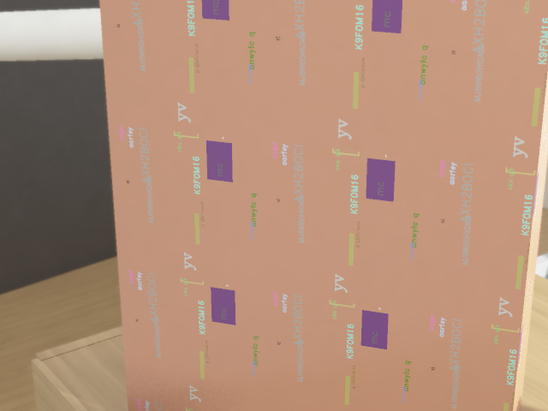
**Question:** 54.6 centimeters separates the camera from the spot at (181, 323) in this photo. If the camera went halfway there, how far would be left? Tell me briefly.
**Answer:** It works out to 27.3 centimeters.

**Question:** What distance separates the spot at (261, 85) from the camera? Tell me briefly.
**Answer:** The camera sees the spot at (261, 85) at a depth of 48.1 centimeters.

